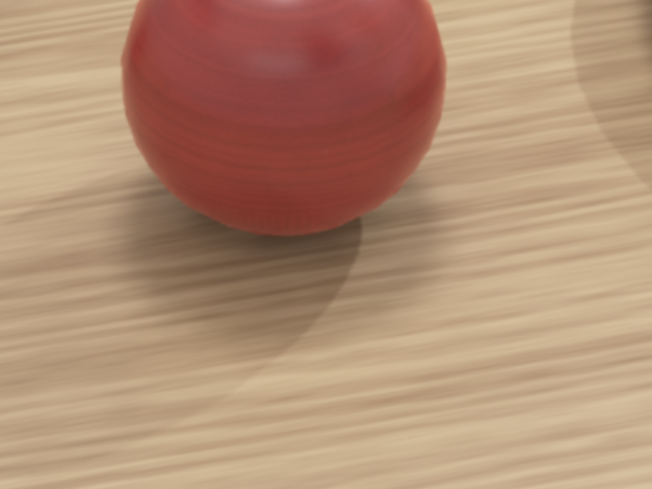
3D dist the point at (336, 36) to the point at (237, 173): 1.6 in.
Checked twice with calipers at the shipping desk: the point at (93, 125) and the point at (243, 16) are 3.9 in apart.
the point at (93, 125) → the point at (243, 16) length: 3.9 in.
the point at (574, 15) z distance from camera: 41 in.
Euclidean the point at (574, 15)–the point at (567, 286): 4.9 in.
